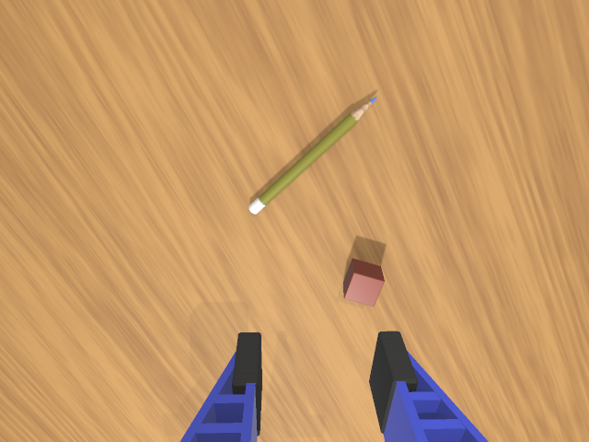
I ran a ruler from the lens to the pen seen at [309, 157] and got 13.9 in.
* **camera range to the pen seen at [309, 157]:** 13.9 in
